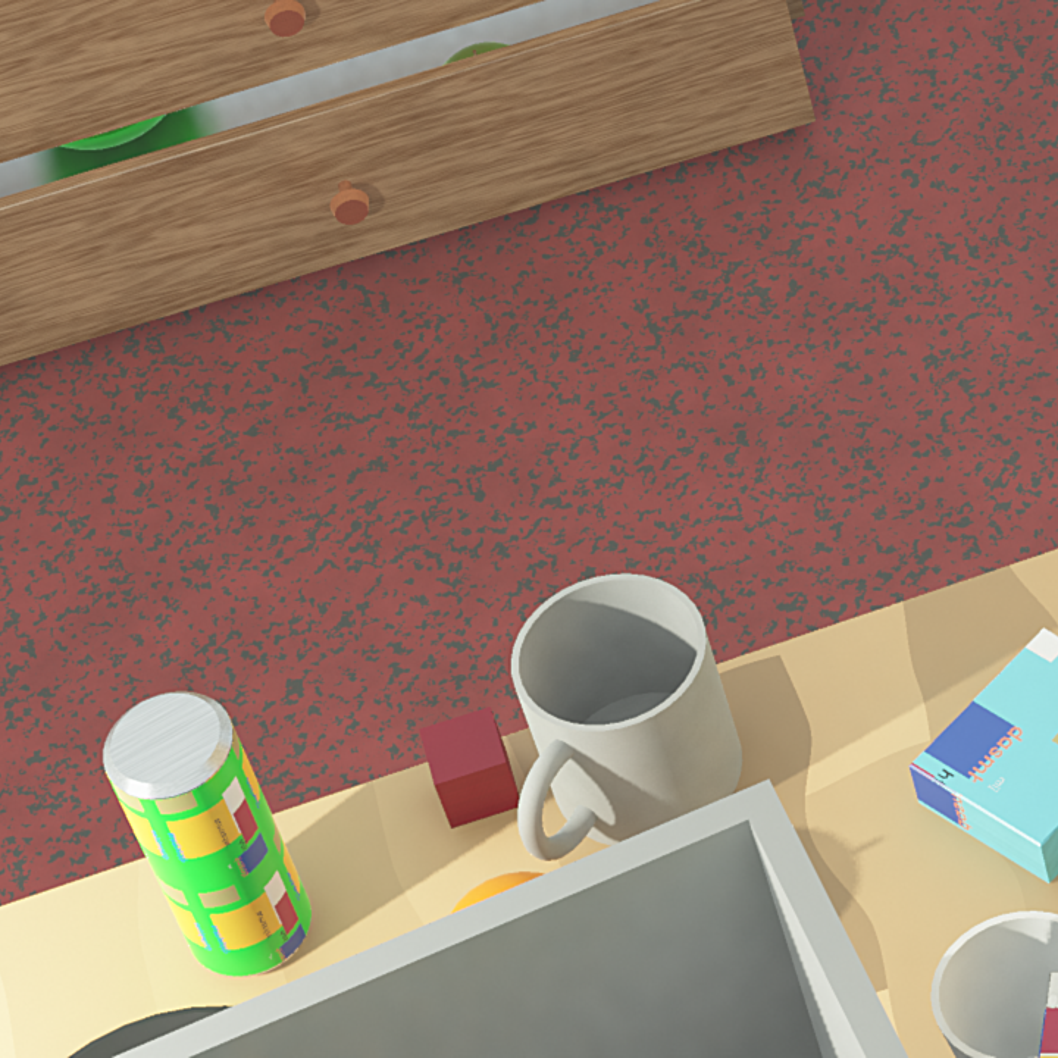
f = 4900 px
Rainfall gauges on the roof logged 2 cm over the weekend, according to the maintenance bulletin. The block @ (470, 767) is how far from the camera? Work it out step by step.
Actual size ≈ 3.3 cm
Edge pixels: (432, 779), (508, 755)
Apparent size = √((508 − 432)² + (779 − 755)²) = 80 px
Distance from the camera = focal length × actual size ÷ apparent size = 4900 × 3.3 ÷ 80 = 202.1 cm
